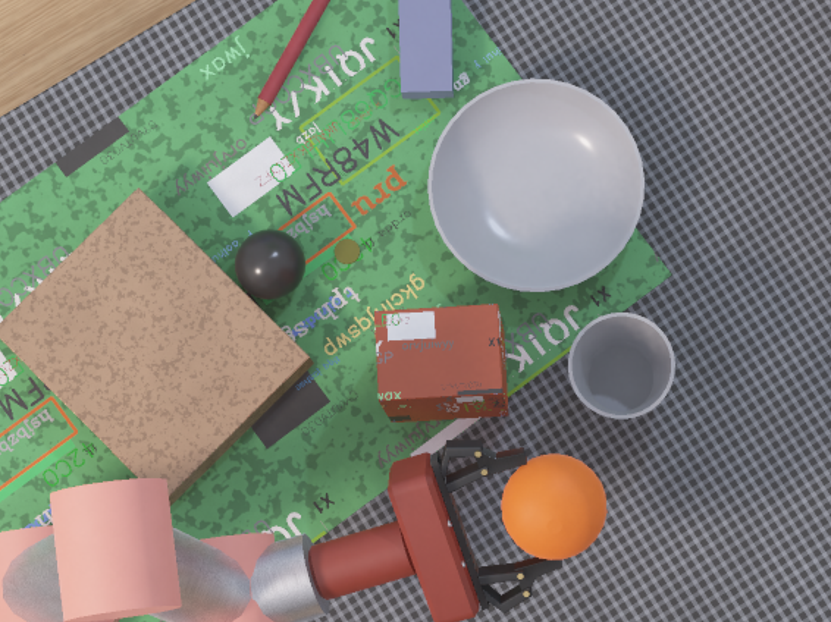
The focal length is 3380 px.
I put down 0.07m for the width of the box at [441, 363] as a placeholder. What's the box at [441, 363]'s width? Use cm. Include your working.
Distance ≈ 255.5 cm
Edge pixels: (378, 367), (504, 359)
Apparent size = √((504 − 378)² + (367 − 359)²) = 126 px
True size = distance × apparent size / focal length = 255.5 × 126 / 3380 = 9.5 cm
